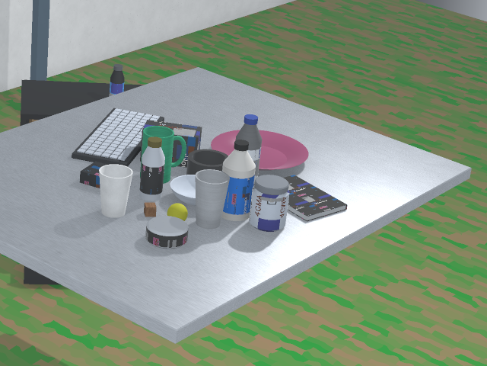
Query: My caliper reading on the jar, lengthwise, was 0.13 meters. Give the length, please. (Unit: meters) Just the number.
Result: 0.13
